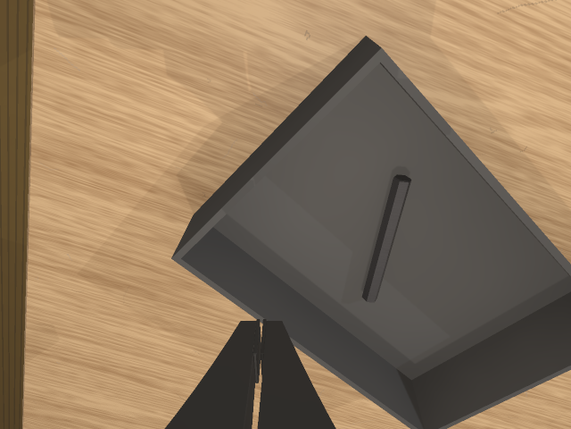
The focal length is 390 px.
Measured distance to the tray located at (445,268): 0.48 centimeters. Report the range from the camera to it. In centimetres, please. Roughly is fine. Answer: 0.48 centimeters can't be right. It looks like about 21 centimeters.
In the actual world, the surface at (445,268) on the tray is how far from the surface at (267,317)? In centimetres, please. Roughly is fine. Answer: 10 centimeters
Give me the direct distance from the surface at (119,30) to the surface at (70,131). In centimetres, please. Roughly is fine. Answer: 6 centimeters
